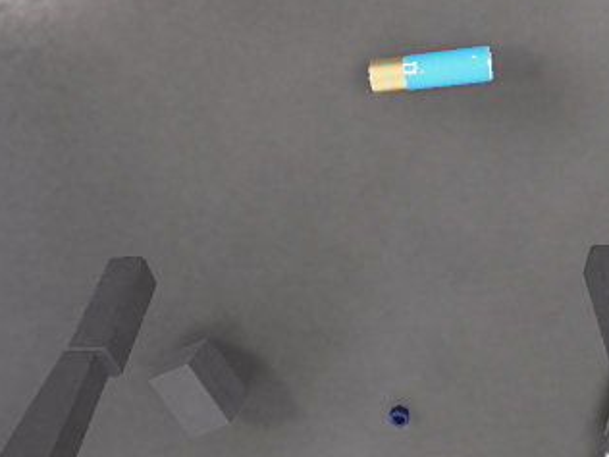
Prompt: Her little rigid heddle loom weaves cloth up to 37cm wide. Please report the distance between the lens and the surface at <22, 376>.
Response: 40.9cm

